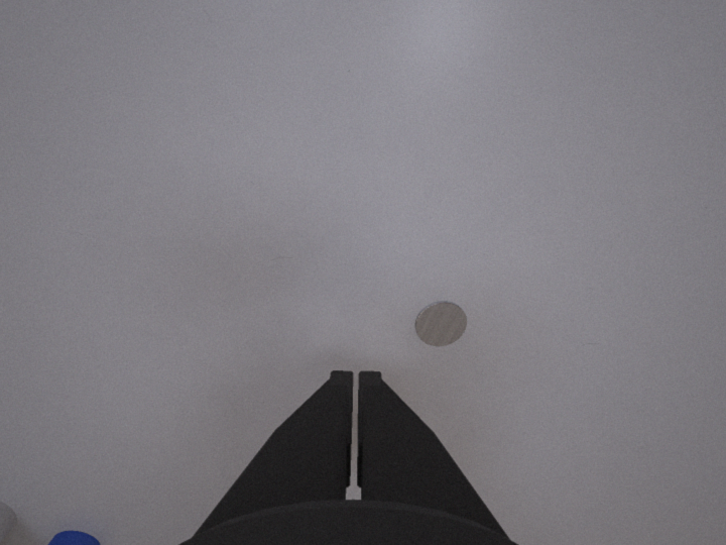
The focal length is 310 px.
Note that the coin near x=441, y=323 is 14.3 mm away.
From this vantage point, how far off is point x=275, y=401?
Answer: About 16.1 cm.
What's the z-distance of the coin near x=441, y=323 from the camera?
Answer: About 14.3 cm, going by the photo. Is 14.3 mm a typo?
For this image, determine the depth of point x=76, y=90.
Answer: Looks like 10.4 cm.
